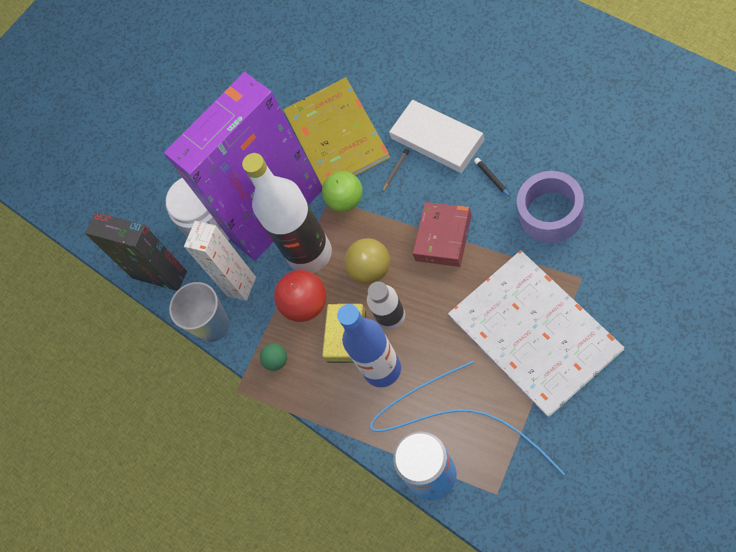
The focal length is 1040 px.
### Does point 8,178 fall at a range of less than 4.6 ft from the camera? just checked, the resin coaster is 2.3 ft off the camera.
no

